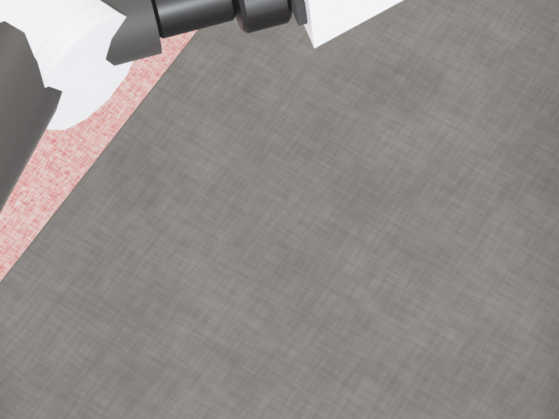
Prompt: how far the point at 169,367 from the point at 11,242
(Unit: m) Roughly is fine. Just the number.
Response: 0.91

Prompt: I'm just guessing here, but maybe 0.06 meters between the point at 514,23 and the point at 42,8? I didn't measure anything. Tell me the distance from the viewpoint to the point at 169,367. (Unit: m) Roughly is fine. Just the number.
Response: 1.18

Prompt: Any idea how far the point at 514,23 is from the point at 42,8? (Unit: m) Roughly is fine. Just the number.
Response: 0.53

